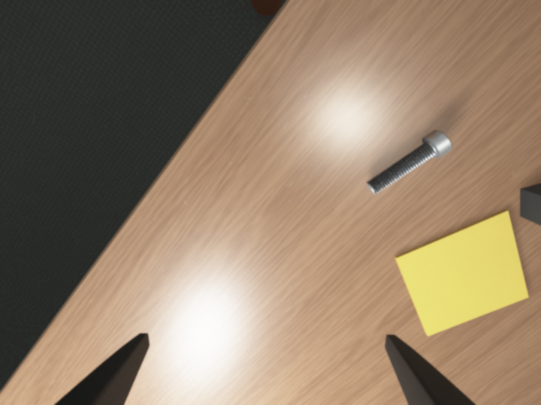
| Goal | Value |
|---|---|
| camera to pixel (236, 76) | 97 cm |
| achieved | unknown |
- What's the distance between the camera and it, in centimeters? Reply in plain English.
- The camera is 20 cm from pixel (236, 76).
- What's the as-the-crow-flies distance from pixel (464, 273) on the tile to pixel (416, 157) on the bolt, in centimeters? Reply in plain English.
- They're about 12 cm apart.
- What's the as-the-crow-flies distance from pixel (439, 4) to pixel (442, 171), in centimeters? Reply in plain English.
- 11 cm
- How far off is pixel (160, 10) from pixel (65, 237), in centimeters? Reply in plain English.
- The distance is about 84 cm.
